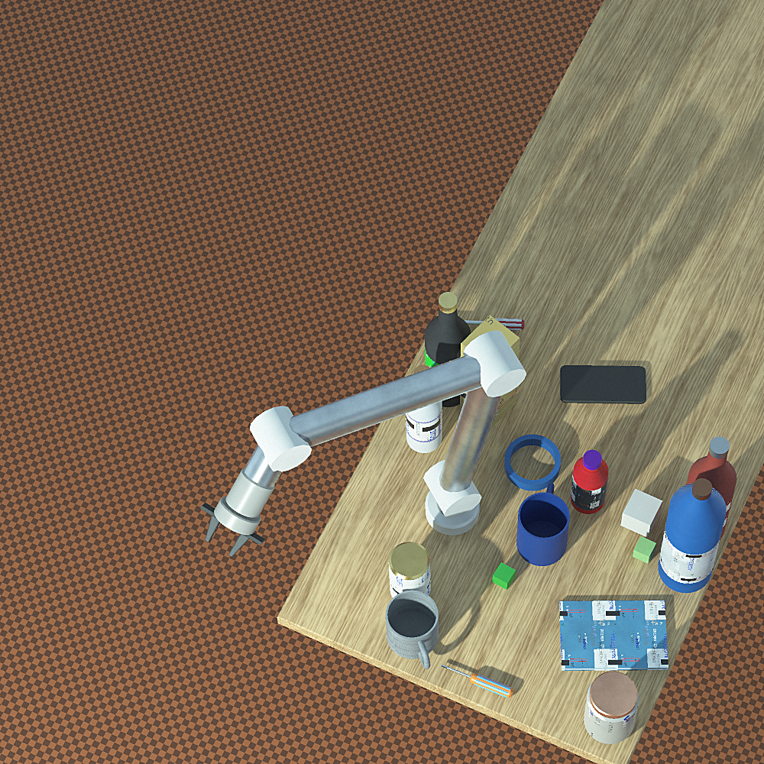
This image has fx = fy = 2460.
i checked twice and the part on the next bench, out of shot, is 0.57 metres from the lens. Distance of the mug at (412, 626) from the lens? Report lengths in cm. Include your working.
Physical size ≈ 8.1 cm
Edge pixels: (386, 629), (438, 629)
Apparent size = 438 − 386 = 52 px
Distance = focal length × physical size / apparent size = 2460 × 8.1 / 52 = 383.2 cm
